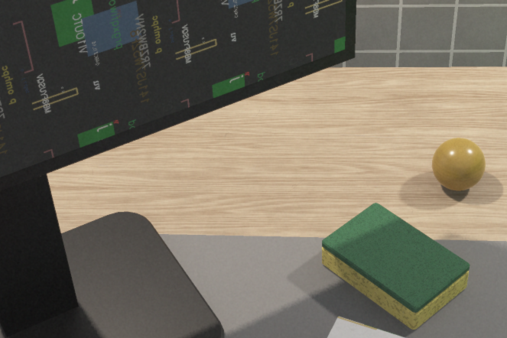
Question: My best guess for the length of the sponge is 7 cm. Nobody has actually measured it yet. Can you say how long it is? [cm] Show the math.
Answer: Depth ~ 76.7 cm
Opposite edges: (343, 225), (447, 301)
Apparent span = sqrt((447 - 343)**2 + (301 - 225)**2) = 129 px
Focal length ~ 1040 px
Real span = depth * apparent span / focal length = 76.7 * 129 / 1040 = 9.5 cm
